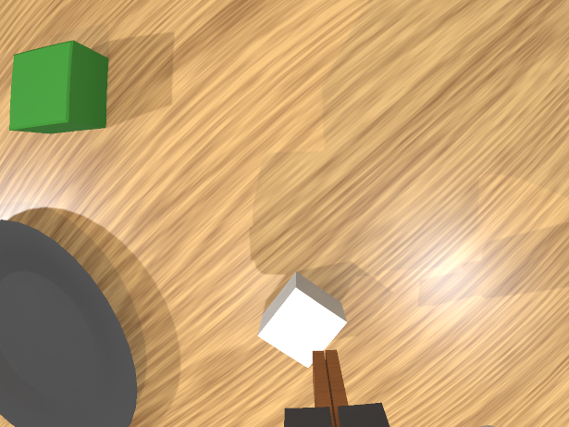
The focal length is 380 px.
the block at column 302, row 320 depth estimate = 19.4 cm
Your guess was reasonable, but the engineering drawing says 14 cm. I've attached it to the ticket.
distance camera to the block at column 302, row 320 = 14 cm
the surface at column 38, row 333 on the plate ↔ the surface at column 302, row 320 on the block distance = 14.4 cm
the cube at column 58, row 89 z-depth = 12.1 cm
